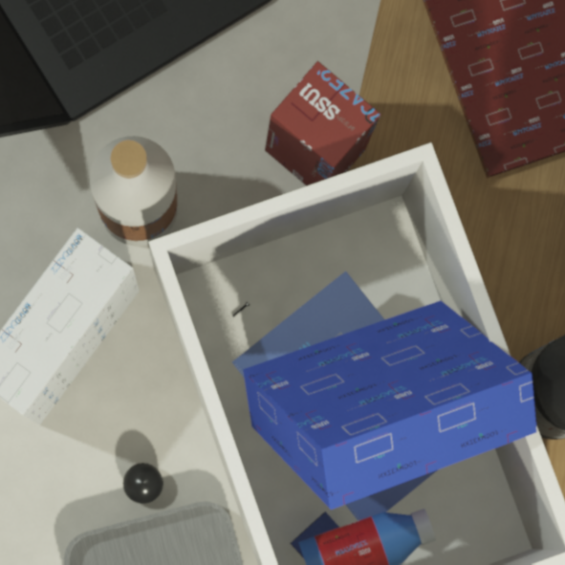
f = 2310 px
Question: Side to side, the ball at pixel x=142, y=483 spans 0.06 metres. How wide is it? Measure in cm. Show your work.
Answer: Actual size ~ 6.0 cm (your figure)
So the width is 6.0 cm.
